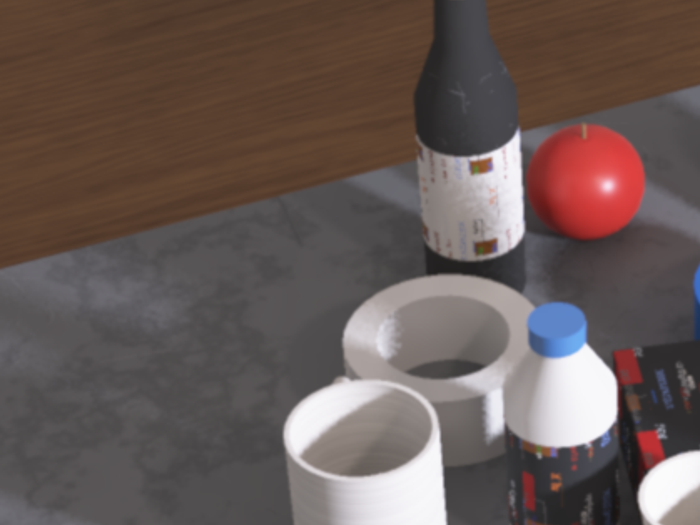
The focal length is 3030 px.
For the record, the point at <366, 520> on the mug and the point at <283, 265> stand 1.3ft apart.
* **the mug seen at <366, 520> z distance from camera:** 6.3ft
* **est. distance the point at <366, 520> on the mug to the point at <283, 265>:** 1.3ft
